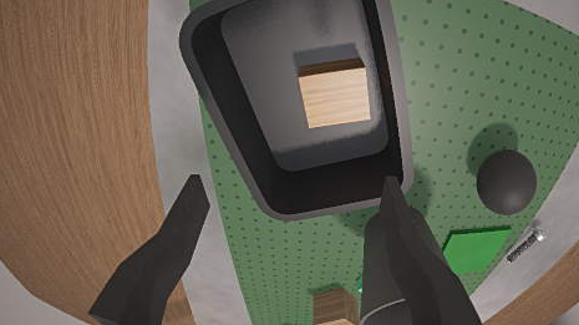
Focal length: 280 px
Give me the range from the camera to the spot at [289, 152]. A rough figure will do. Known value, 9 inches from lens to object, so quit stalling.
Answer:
9 inches
